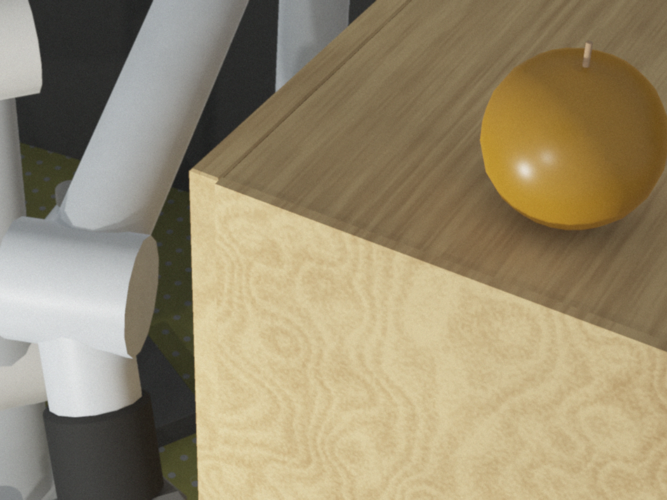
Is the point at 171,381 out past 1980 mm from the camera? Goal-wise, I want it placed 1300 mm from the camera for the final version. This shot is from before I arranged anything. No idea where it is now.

nope

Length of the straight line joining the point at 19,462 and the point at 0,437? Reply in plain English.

Just about 33 mm.

